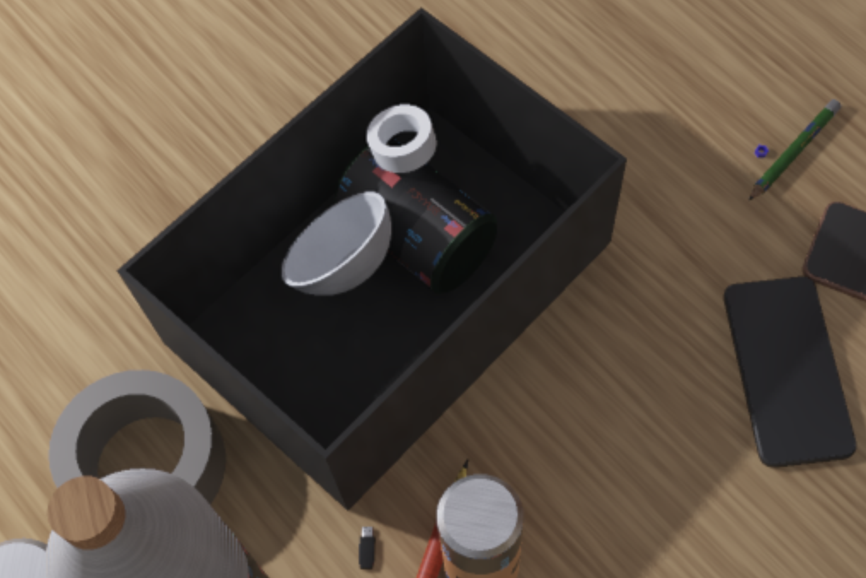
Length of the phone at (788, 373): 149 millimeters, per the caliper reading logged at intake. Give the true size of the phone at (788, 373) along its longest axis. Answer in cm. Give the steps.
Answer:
Physical size = 14.9 cm, as given
So the length is 14.9 cm.
